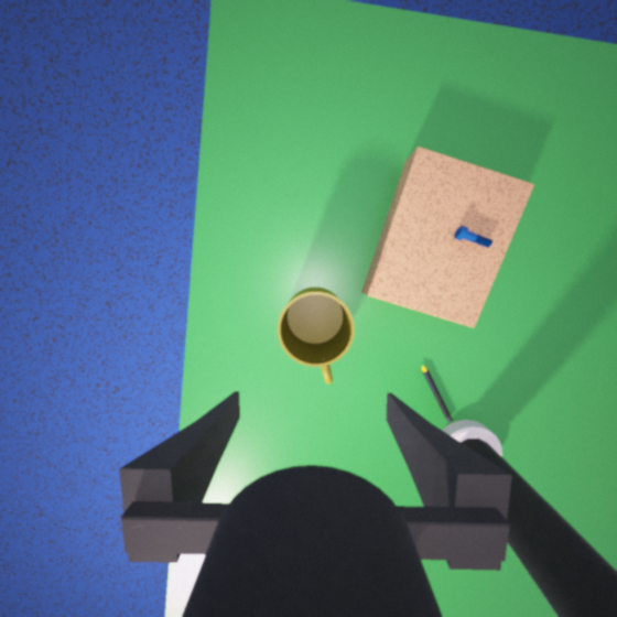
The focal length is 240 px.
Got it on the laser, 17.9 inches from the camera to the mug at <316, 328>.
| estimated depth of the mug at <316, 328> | 17.9 inches |
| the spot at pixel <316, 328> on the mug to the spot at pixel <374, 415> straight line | 8.4 inches |
